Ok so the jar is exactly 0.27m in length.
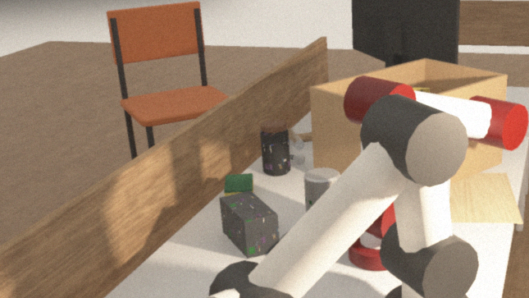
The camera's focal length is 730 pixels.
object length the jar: 0.27m
